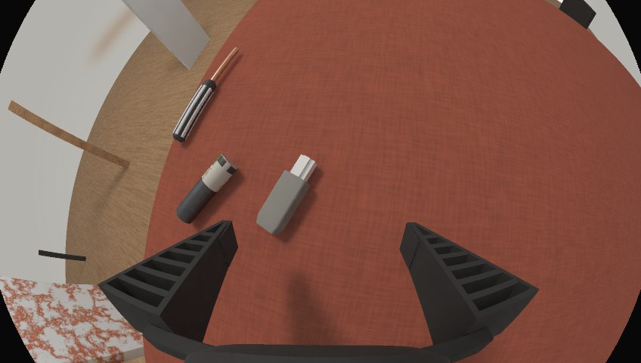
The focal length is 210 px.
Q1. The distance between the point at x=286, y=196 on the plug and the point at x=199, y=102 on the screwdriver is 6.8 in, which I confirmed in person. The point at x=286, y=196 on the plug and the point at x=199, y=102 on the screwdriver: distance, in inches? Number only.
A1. 6.8

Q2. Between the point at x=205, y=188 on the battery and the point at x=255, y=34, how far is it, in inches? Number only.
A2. 9.7

